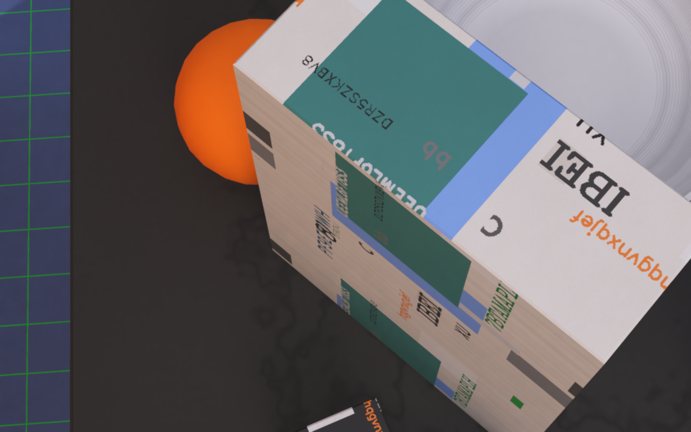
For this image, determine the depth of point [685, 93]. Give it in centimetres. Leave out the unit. 61.2
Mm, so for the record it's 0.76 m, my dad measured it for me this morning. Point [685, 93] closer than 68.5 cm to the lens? no
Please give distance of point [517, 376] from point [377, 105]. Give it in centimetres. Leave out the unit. 15
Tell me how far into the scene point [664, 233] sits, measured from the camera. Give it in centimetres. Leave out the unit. 48
